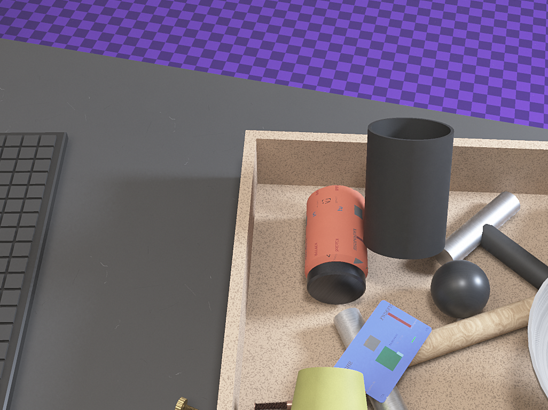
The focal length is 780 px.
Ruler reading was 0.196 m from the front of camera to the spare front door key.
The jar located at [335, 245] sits 0.736 m from the camera.
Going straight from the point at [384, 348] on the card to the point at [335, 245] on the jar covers 0.106 m.
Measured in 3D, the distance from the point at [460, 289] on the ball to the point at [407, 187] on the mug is 0.11 m.
